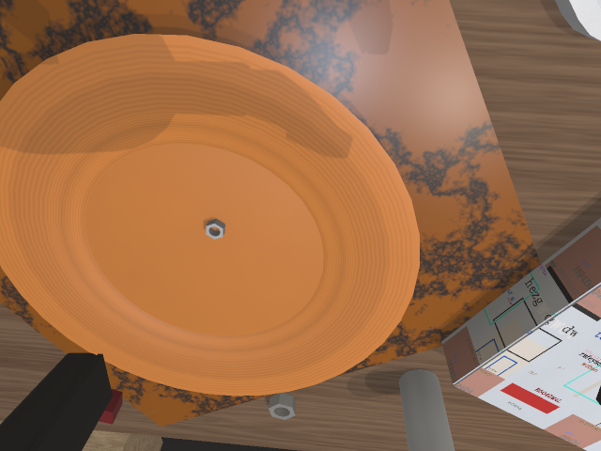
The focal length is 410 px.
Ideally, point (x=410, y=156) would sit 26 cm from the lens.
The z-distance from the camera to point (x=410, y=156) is 20 cm.
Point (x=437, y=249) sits 23 cm from the camera.
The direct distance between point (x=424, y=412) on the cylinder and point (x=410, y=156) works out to 17 cm.
